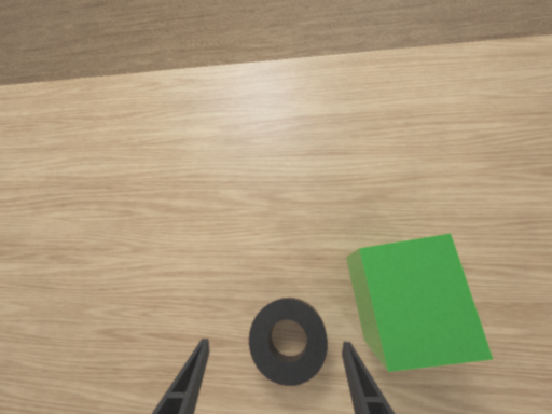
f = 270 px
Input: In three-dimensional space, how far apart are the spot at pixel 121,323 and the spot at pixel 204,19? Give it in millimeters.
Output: approx 1432 mm
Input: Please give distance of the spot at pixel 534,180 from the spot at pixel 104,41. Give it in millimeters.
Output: Close to 1732 mm.
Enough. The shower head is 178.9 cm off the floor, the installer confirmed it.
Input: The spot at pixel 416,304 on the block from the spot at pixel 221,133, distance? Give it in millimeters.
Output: That's roughly 247 mm.
